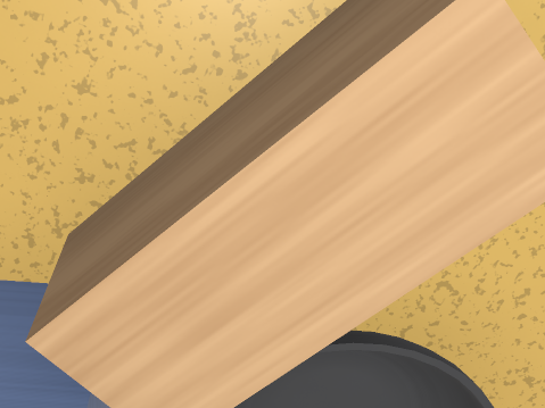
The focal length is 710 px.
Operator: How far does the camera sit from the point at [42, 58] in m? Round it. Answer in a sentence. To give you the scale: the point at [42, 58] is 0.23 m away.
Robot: Seen from the camera, the point at [42, 58] lies at a depth of 0.23 m.
